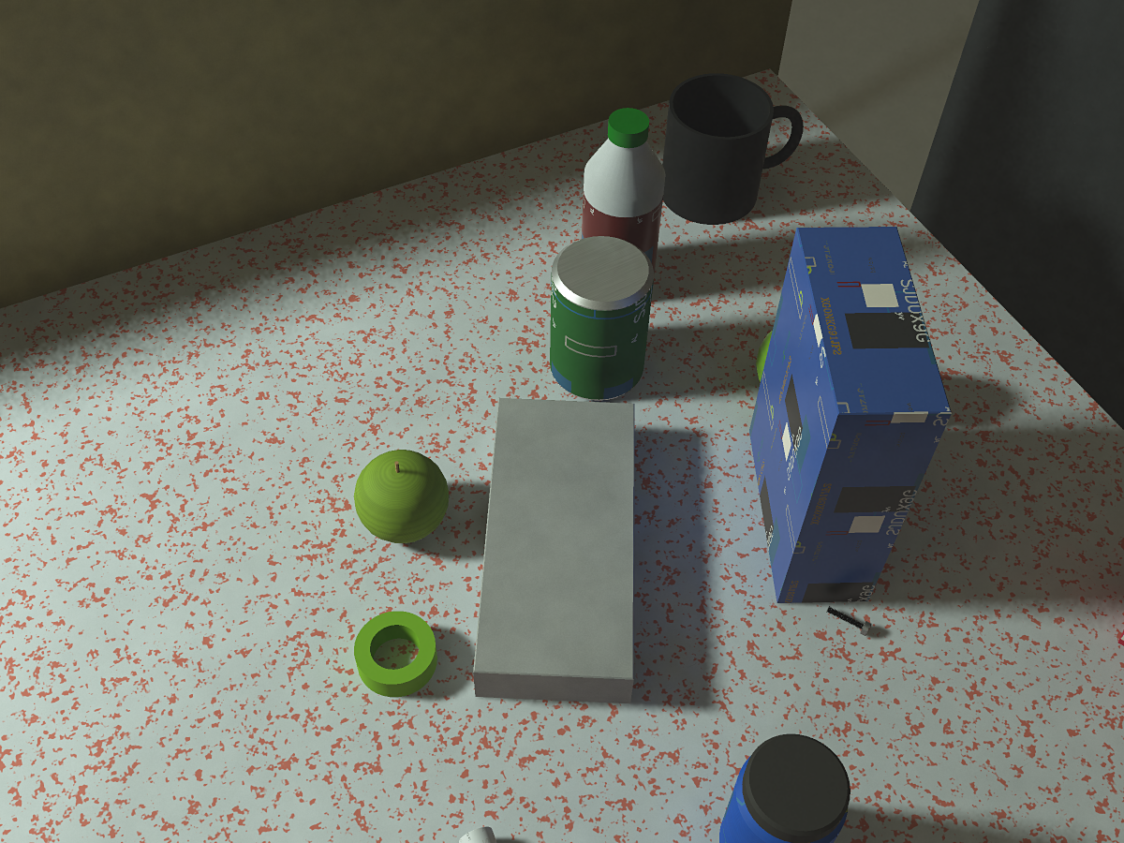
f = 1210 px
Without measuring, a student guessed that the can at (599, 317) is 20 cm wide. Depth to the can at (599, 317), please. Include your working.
Physical size ~ 7.1 cm
Edge pixels: (551, 314), (648, 321)
Apparent size = sqrt((648 - 551)**2 + (321 - 314)**2) = 97 px
Distance from the camera = focal length * physical size / apparent size = 1210 * 7.1 / 97 = 88.6 cm
